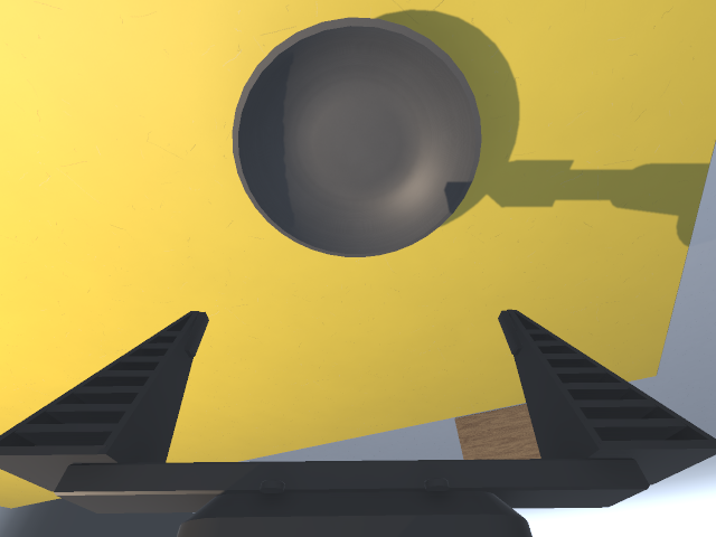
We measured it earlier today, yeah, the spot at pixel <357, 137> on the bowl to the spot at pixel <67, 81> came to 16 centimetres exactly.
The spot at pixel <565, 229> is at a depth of 25.8 centimetres.
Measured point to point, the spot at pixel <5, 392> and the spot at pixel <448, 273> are 55.4 centimetres apart.
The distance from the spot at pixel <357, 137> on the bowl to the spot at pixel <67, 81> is 16 centimetres.
